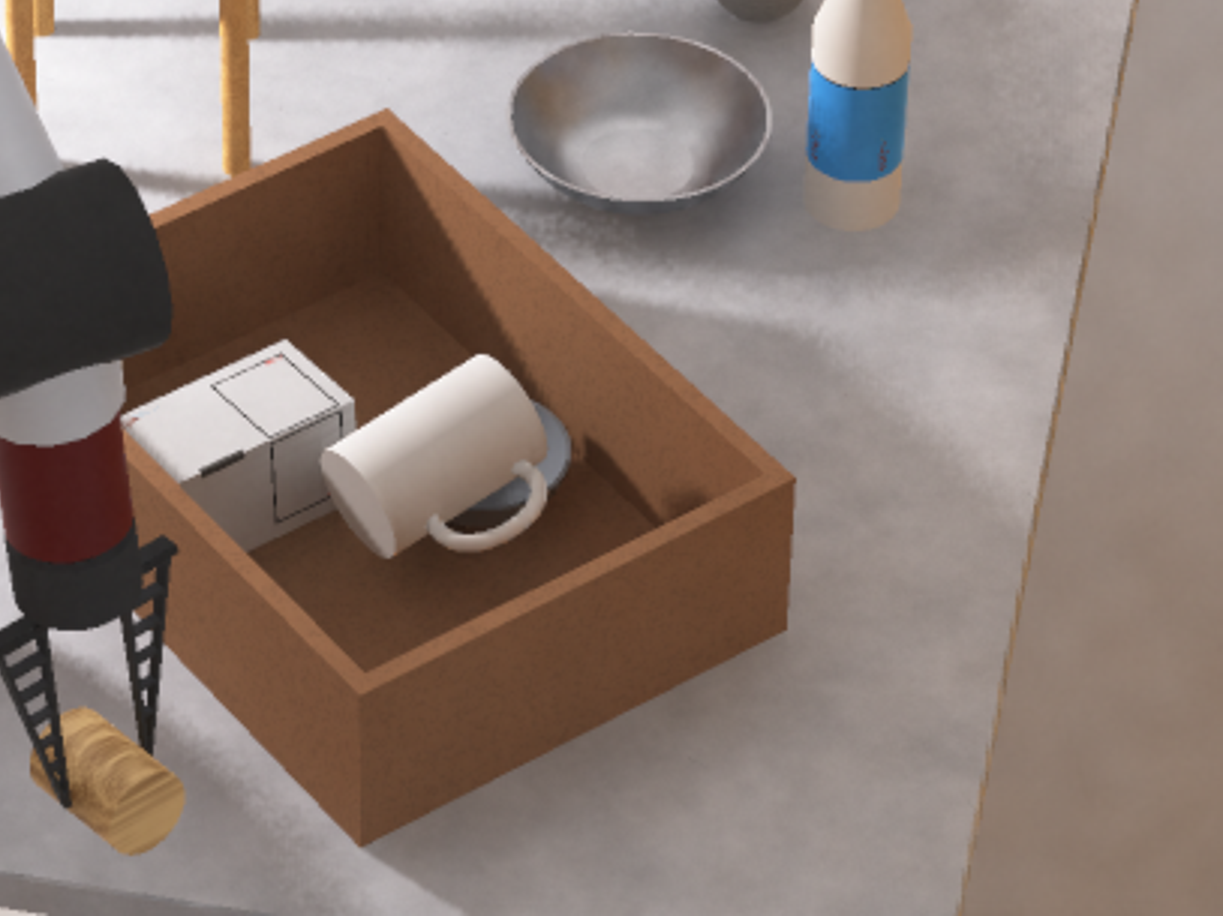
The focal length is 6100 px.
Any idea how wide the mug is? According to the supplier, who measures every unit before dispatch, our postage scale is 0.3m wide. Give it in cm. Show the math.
Distance from the camera ≈ 350.8 cm
Edges: (356, 533), (539, 418)
Apparent size = sqrt((539 - 356)^2 + (533 - 418)^2) = 216 px
True size = distance from the camera * apparent size / focal length = 350.8 * 216 / 6100 = 12.4 cm
